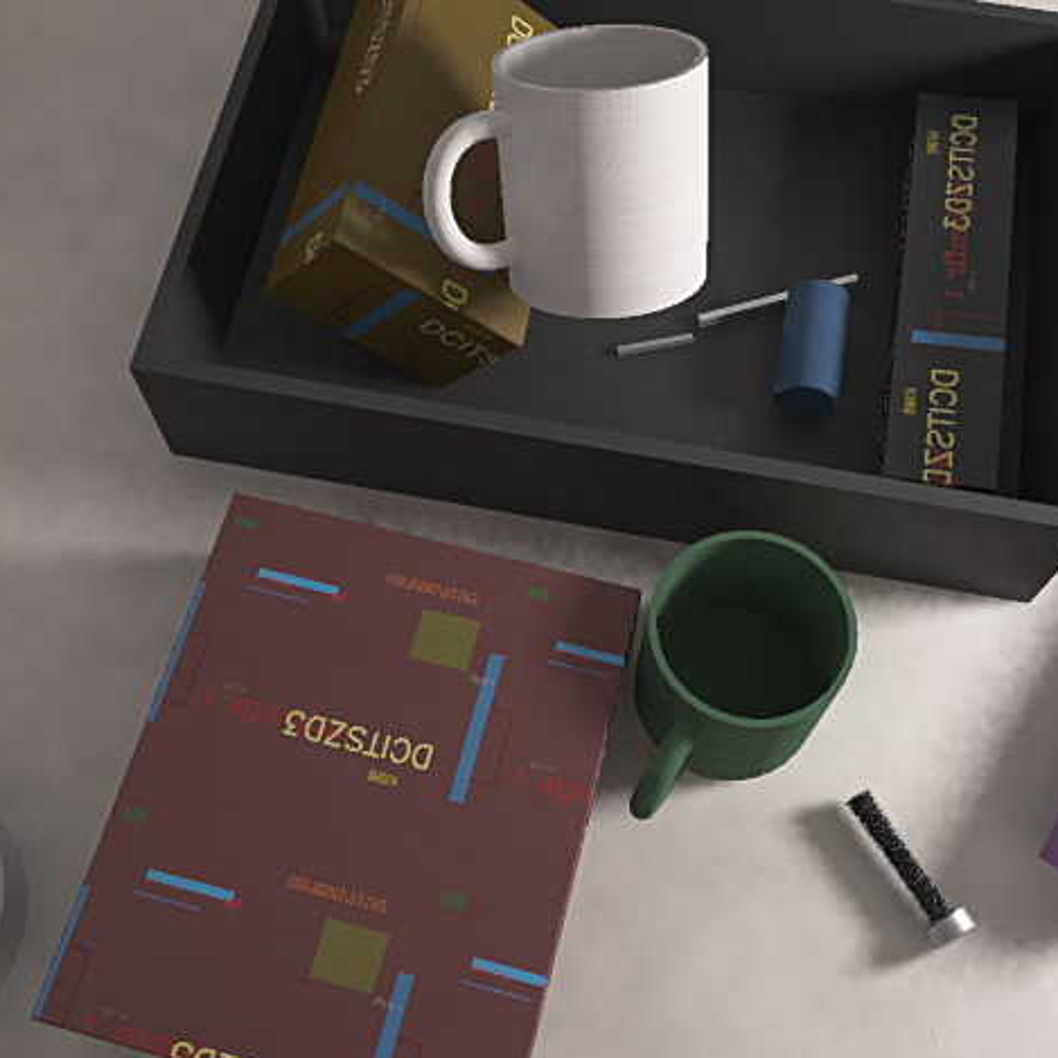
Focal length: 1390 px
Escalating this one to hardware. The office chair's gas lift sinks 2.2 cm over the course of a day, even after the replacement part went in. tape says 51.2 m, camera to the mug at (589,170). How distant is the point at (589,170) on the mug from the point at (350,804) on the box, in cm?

24.6 cm

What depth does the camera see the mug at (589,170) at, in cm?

I think there's been a mix-up: it looks like 51.2 cm, not 51.2 m.

